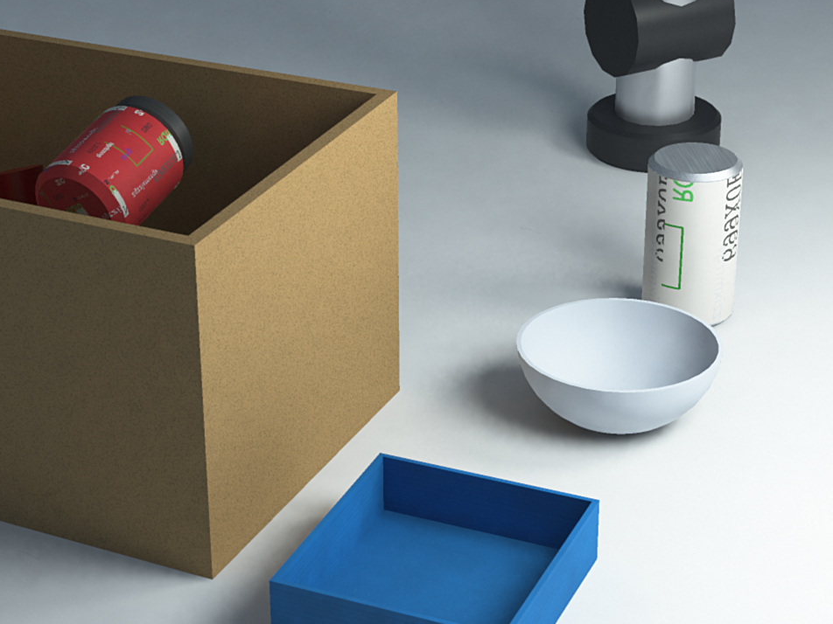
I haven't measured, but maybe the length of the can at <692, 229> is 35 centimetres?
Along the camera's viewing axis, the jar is 139 centimetres out.
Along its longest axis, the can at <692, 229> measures 12 centimetres.
